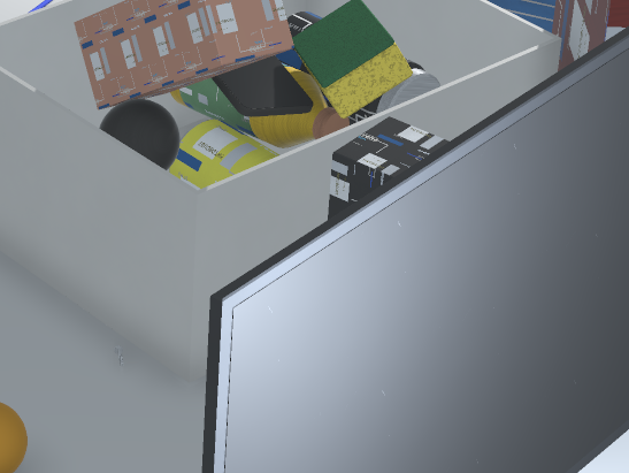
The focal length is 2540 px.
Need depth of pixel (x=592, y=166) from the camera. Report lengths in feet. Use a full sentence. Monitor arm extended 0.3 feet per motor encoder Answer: In camera coordinates, pixel (x=592, y=166) has a depth of 5.2 feet.
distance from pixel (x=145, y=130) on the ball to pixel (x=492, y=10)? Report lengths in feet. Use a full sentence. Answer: Going straight from pixel (x=145, y=130) on the ball to pixel (x=492, y=10) covers 1.1 feet.
